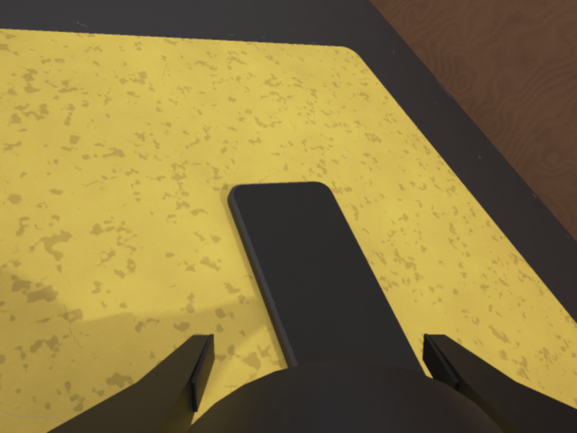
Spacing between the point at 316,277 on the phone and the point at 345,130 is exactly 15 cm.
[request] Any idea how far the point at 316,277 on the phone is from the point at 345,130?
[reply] 15 cm
